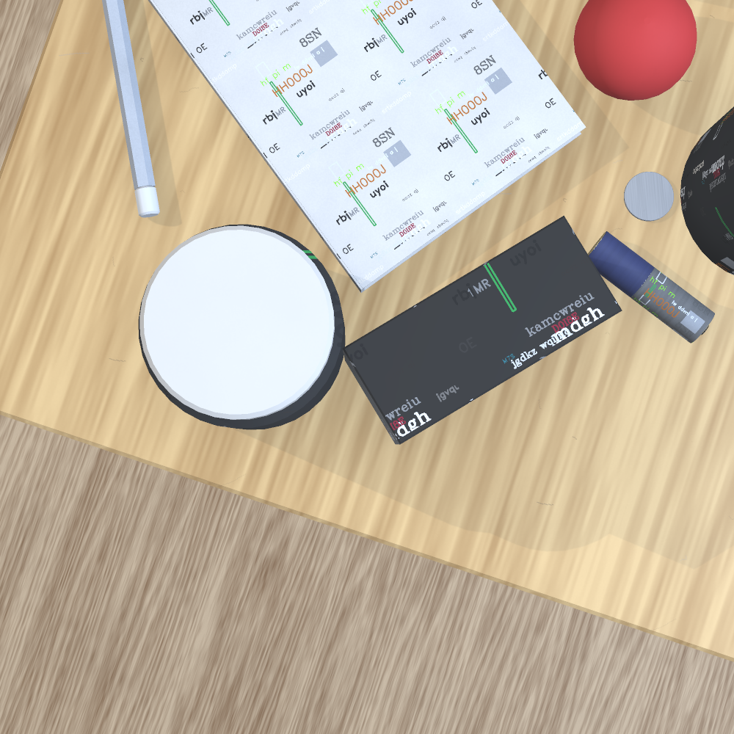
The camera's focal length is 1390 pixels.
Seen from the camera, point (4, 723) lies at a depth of 50.8 inches.
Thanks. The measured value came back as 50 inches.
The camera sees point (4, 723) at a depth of 50 inches.
